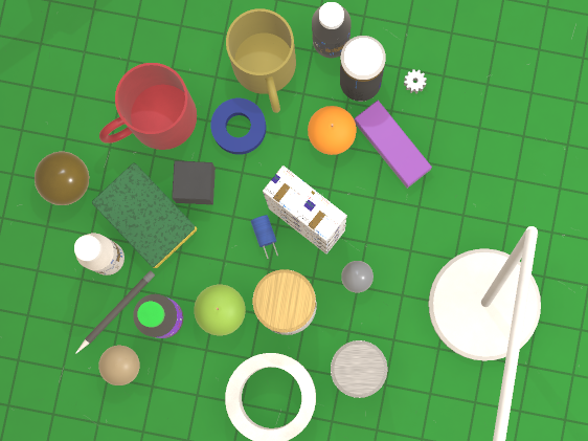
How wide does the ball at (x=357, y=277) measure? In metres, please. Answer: 0.04 m
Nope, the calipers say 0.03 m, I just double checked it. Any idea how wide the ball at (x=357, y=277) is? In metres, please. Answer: 0.03 m
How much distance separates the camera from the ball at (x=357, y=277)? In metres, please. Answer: 1.3 m
